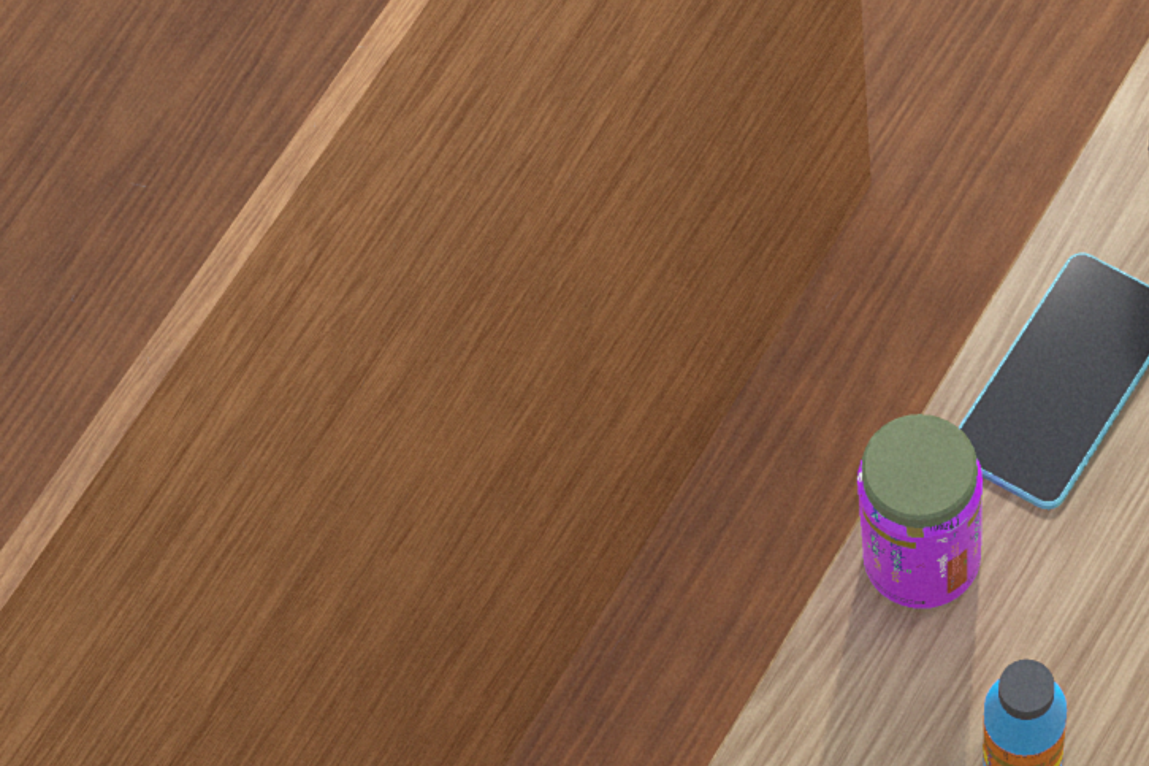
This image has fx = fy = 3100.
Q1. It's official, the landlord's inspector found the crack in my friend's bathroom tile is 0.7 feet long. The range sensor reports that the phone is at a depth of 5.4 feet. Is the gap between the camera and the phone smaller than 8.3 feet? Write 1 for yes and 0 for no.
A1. 1

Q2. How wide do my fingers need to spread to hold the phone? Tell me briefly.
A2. 0.2 feet wide.

